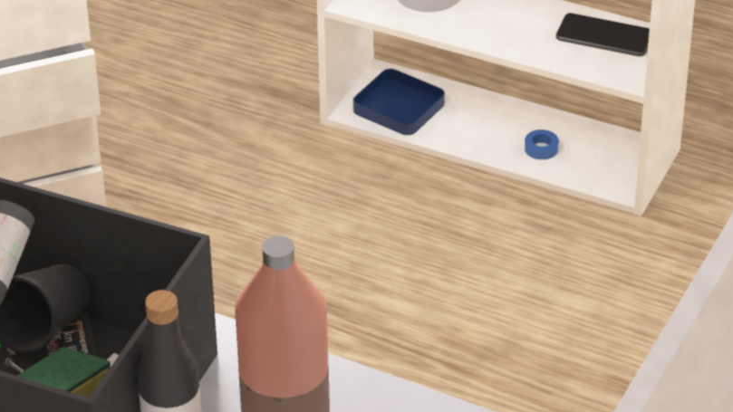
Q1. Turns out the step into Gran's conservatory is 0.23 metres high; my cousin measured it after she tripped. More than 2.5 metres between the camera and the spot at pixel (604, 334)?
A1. yes

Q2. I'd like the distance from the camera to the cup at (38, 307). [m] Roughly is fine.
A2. 2.6 metres

